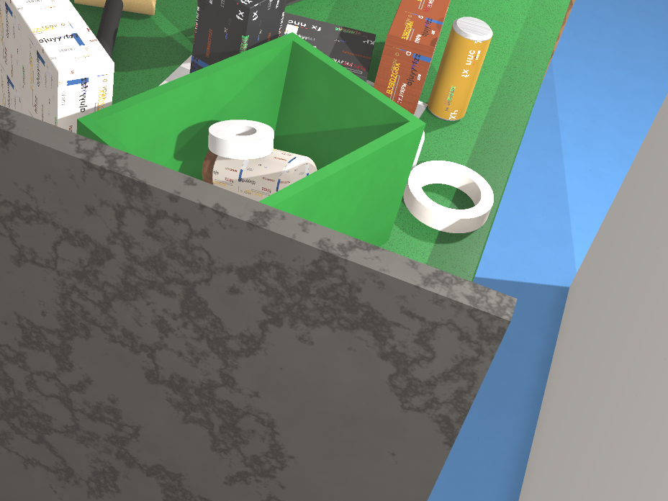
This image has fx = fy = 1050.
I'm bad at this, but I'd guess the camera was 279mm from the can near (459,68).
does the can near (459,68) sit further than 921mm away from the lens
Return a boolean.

true

